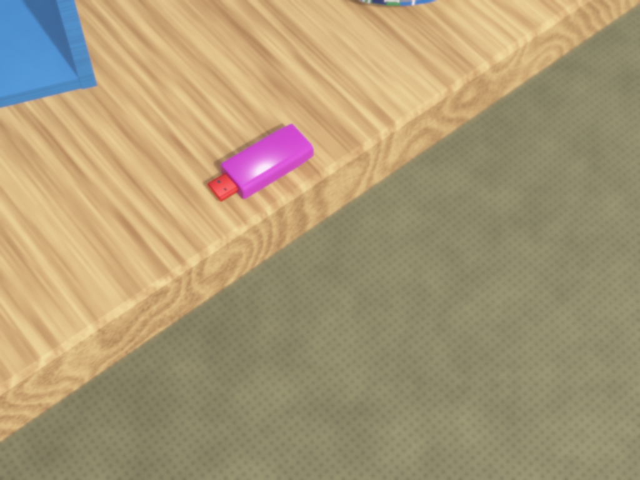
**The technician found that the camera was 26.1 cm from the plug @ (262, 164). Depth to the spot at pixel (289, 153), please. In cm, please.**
26.3 cm

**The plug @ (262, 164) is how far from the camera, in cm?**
26.1 cm

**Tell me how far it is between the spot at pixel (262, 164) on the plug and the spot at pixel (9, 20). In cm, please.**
8.6 cm

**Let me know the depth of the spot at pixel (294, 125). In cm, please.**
26.7 cm

